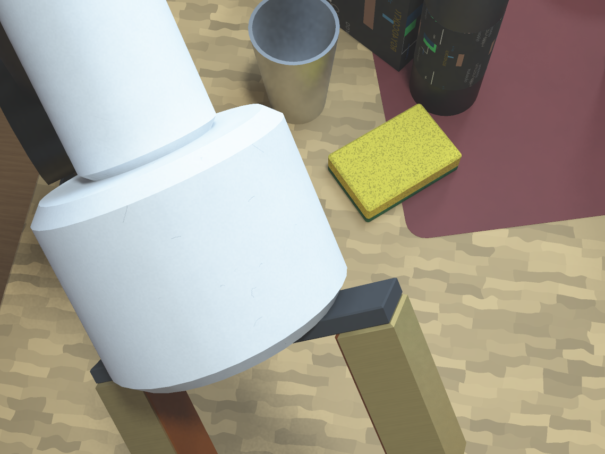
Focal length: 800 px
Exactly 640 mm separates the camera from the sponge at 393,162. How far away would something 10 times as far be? 6400 mm
